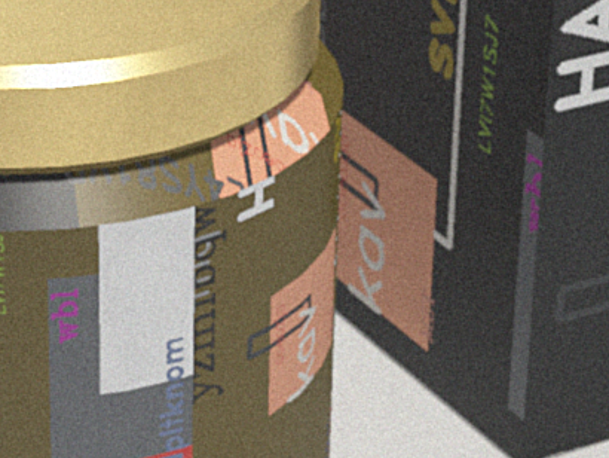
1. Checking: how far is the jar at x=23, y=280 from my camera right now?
36.1 centimetres
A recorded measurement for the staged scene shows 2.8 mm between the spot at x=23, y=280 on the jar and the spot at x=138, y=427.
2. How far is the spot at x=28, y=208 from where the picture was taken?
35.8 centimetres
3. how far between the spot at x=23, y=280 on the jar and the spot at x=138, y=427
2.8 mm can't be right. It looks like about 2.8 centimetres.
